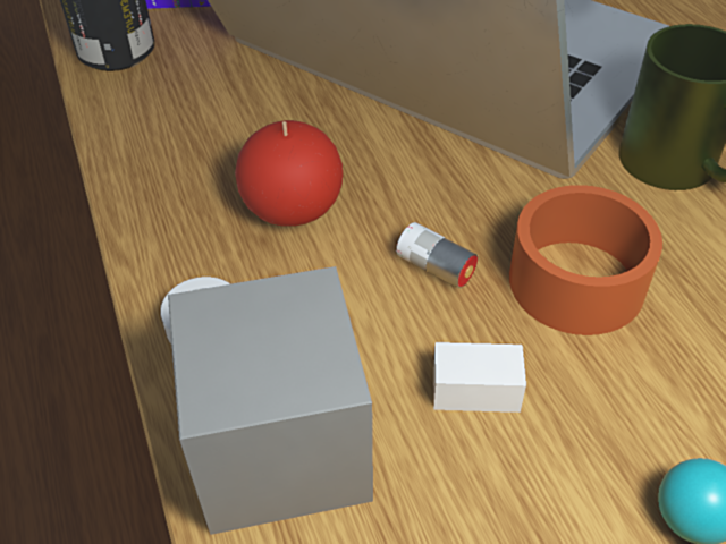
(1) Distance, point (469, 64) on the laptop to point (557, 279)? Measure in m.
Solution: ~0.162 metres
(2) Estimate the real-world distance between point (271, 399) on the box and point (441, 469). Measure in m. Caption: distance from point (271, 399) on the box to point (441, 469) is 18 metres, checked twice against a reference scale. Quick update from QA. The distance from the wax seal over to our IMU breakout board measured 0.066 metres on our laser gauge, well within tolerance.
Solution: I think there's been a mix-up: it looks like 0.133 metres, not 18 metres.
